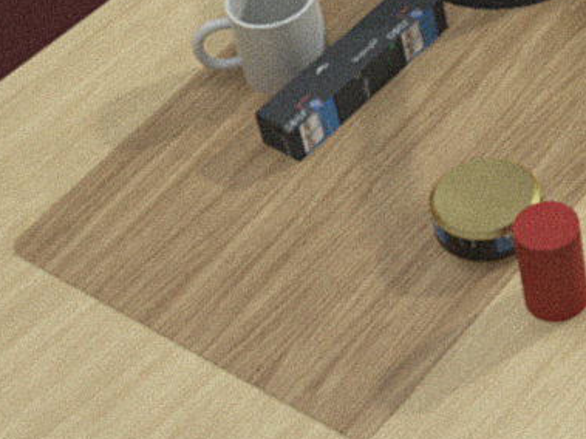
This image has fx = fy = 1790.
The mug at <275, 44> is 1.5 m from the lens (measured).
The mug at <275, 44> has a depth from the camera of 1.5 m.
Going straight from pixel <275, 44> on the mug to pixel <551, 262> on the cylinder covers 0.36 m.
